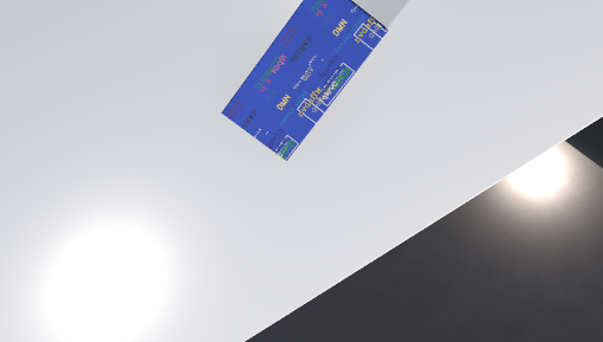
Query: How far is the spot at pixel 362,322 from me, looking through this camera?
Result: 148.6cm
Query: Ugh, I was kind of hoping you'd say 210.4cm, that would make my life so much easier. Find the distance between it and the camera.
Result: 148.6cm
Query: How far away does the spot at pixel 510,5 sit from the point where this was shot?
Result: 50.5cm
